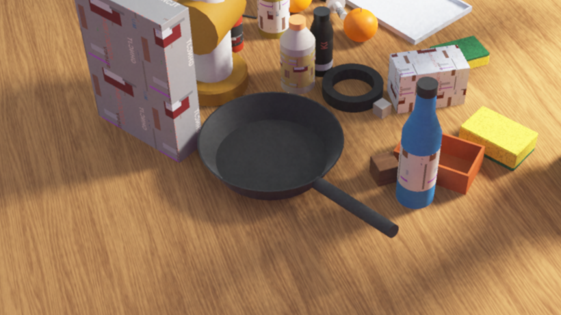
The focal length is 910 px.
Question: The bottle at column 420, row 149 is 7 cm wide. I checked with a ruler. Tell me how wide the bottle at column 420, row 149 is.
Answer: 7 cm

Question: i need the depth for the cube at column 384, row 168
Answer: 177 cm

